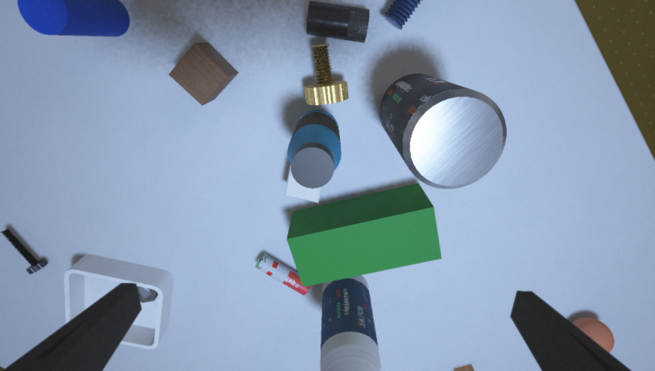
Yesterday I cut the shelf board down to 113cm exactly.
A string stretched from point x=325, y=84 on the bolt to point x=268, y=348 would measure 34.3cm.
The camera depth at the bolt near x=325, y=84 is 29.8cm.
